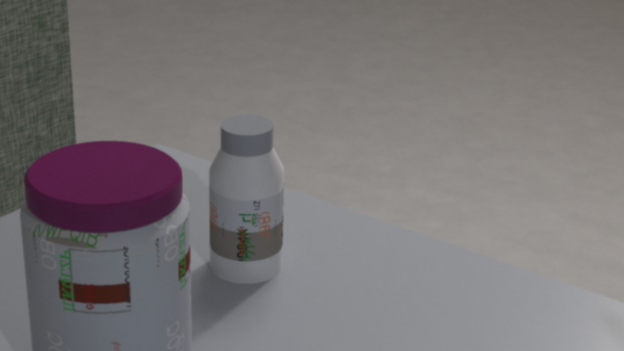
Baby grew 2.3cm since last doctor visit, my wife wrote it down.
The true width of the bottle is 4.2cm.
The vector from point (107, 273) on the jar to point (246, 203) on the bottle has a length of 14.8cm.
